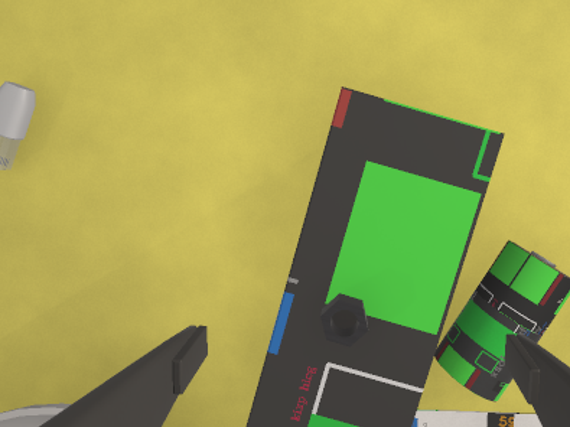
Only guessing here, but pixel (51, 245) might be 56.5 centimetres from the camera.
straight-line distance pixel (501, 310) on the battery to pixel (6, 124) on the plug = 22.6 centimetres
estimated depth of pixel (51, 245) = 26.1 centimetres
